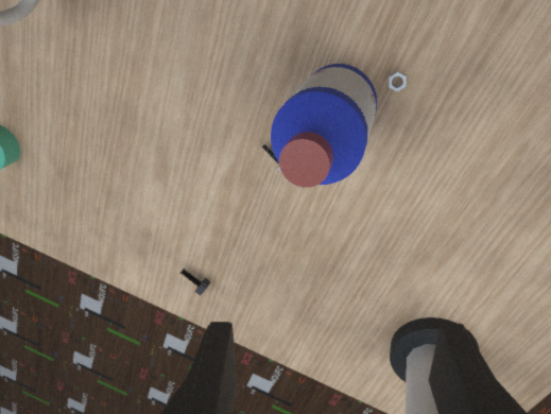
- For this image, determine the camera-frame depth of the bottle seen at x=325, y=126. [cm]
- 26.8 cm
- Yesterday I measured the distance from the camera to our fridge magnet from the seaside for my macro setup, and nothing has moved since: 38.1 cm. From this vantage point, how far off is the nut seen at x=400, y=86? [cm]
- 34.6 cm
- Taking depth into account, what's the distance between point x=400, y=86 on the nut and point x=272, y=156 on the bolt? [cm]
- 12.4 cm
